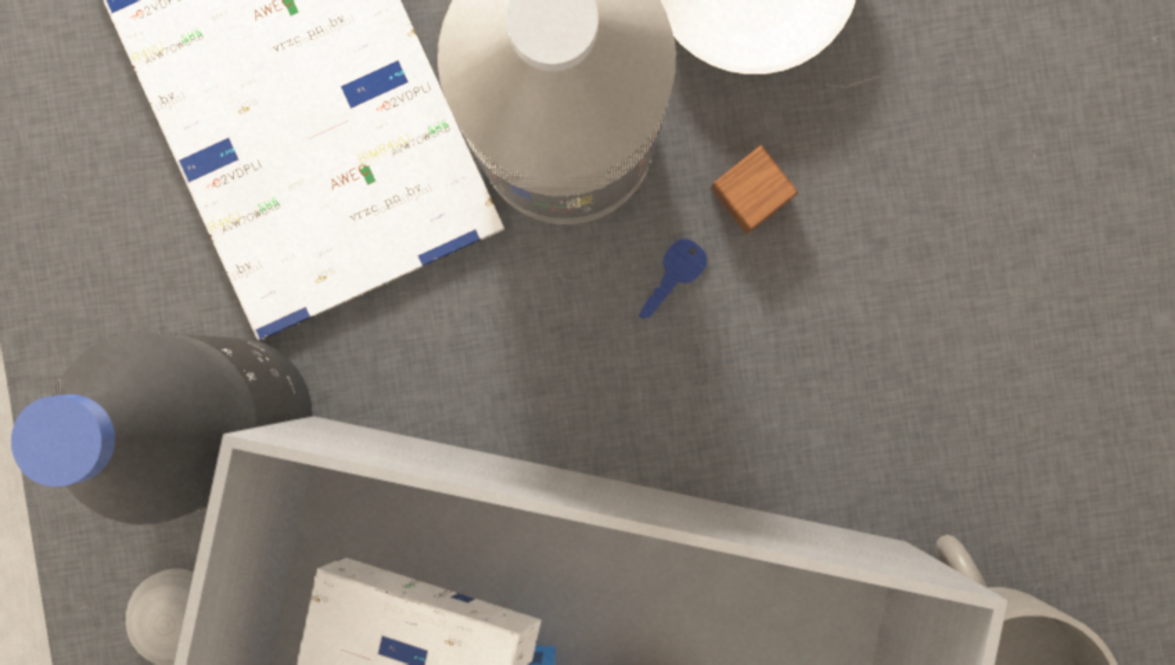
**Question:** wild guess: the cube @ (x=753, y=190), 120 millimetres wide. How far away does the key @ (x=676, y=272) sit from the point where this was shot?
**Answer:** 895 millimetres.

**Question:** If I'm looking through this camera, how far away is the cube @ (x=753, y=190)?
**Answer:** 870 millimetres.

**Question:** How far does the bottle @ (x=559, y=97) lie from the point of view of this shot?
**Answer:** 624 millimetres.

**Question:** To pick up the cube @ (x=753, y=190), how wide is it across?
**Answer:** 32 millimetres.

